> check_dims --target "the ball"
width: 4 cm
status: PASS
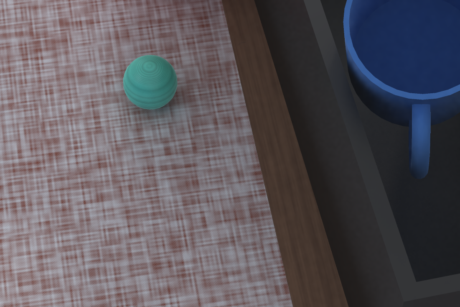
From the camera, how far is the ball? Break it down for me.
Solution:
True size = 4.0 cm, as given
Endpoints: (131, 63), (169, 101)
Apparent size = √((169 - 131)² + (101 - 63)²) = 54 px
Focal length ≈ 1390 px
Depth = focal length × true size / apparent size = 1390 × 4.0 / 54 = 103.0 cm
